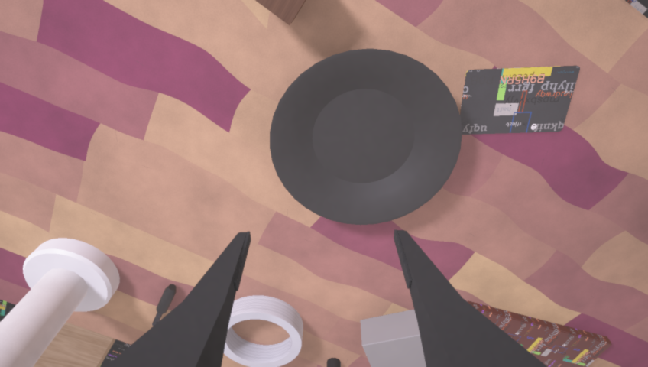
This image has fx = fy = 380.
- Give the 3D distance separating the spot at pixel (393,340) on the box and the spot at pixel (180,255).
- 24.3 cm.
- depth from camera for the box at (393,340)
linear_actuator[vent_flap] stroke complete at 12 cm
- 40.2 cm.
